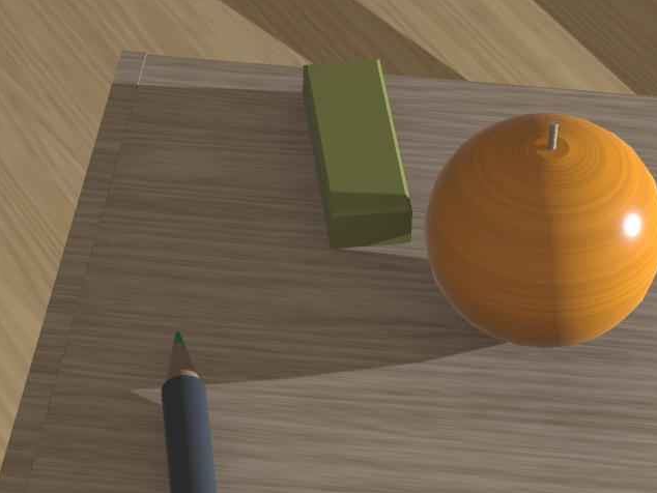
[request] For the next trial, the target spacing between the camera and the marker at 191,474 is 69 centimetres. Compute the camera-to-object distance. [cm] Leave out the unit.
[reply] 77.9
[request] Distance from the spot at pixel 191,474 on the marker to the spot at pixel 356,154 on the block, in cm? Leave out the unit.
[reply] 15.5
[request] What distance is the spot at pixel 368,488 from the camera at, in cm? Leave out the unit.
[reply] 79.5
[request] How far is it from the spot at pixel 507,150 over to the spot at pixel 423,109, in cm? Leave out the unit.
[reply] 12.5
